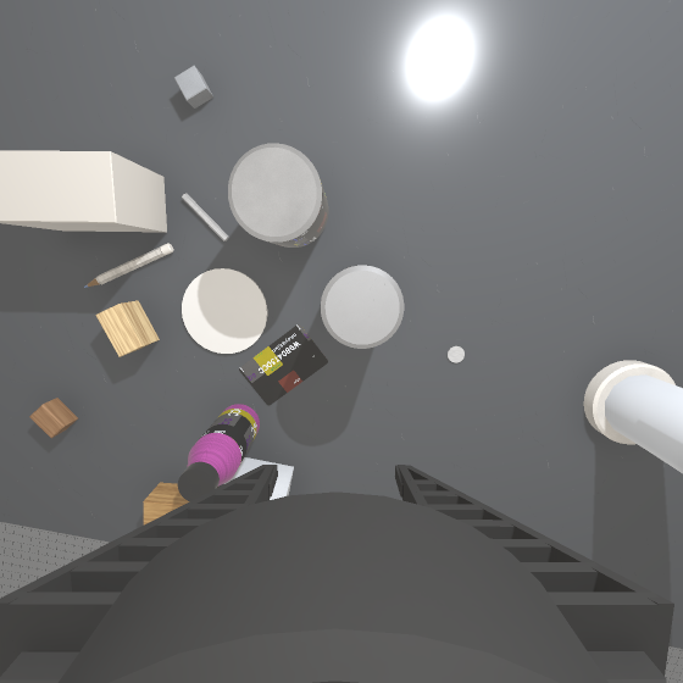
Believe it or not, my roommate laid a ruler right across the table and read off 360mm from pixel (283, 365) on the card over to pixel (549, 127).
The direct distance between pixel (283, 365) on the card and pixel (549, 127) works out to 360mm.
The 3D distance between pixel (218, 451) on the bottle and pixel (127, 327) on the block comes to 160mm.
